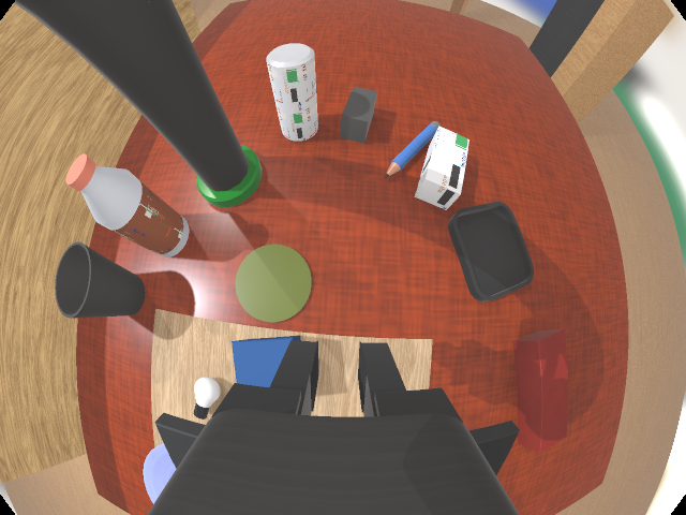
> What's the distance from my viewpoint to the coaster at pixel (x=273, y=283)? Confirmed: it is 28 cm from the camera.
28 cm
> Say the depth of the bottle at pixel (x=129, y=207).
approximately 18 cm
